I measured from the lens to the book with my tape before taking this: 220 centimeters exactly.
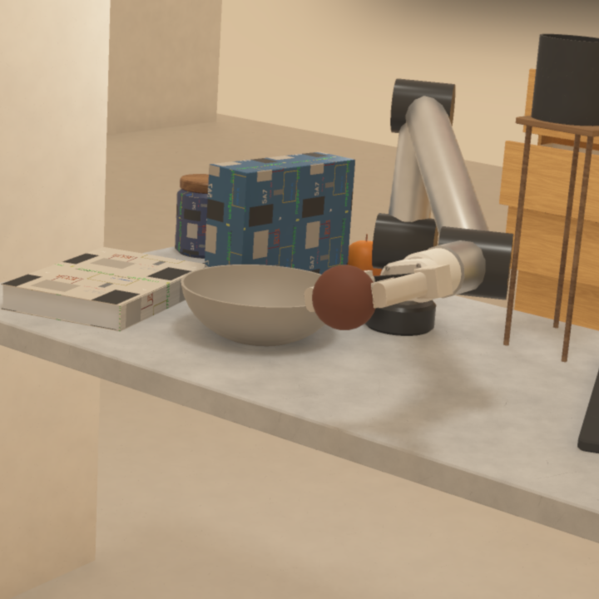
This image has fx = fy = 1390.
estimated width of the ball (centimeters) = 7
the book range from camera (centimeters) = 220
